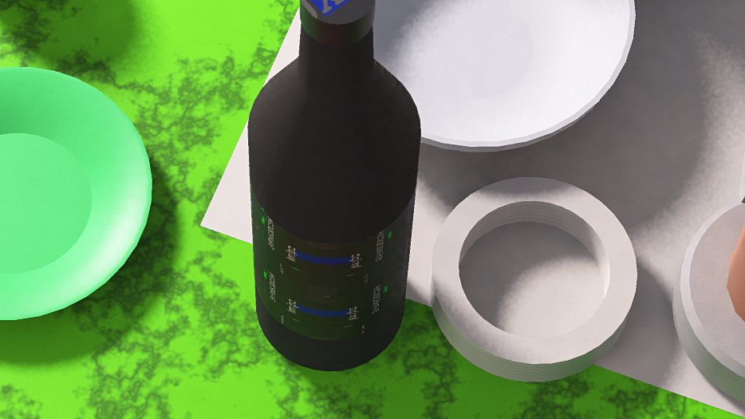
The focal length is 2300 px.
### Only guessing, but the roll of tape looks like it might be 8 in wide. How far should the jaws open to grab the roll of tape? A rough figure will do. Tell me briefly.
Just about 4 in.

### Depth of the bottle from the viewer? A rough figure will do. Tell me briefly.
It's about 39 in away.

